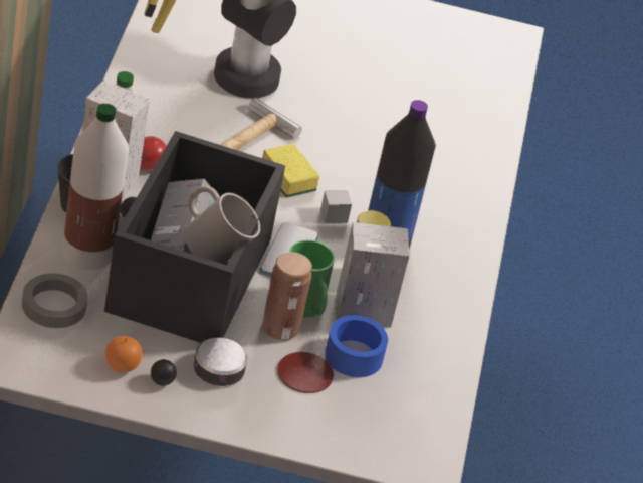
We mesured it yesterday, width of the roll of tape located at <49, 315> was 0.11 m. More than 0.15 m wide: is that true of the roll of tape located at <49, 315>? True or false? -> false
